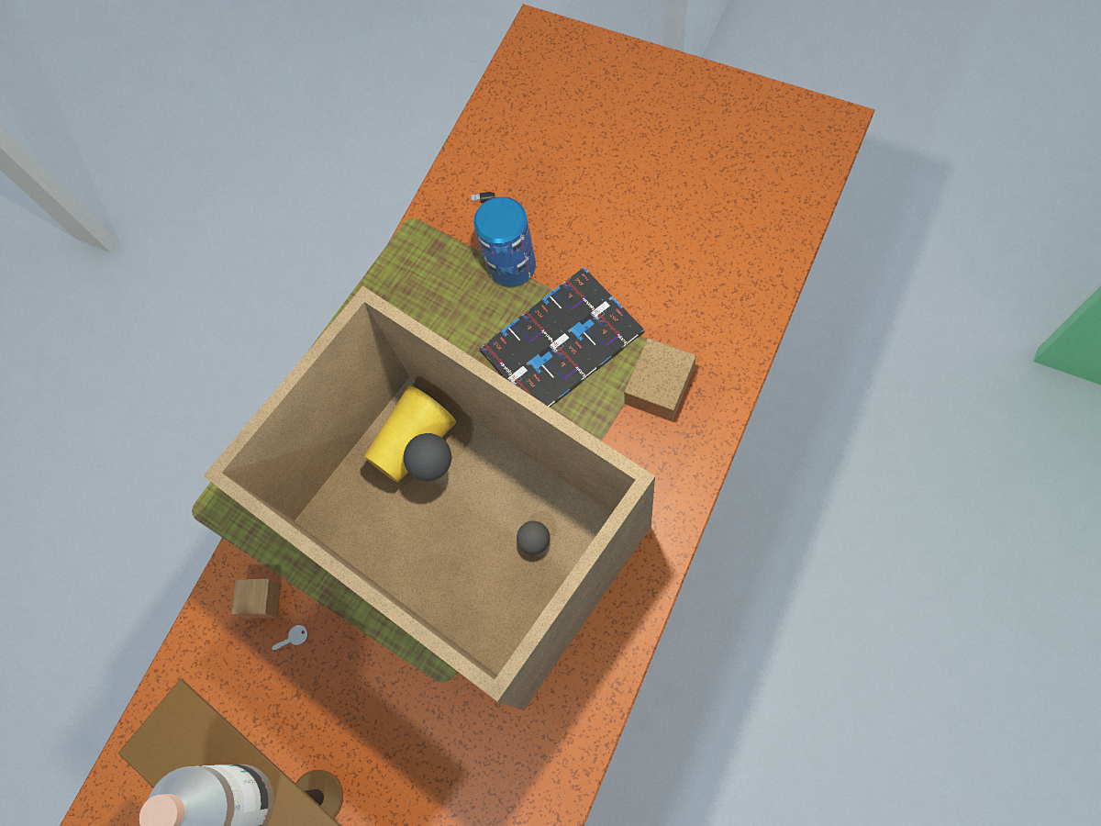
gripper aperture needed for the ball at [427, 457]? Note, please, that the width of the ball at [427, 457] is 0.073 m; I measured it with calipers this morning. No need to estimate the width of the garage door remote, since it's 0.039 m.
0.073 m
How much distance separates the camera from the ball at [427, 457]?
Roughly 1.452 m
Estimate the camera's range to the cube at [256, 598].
Roughly 1.481 m
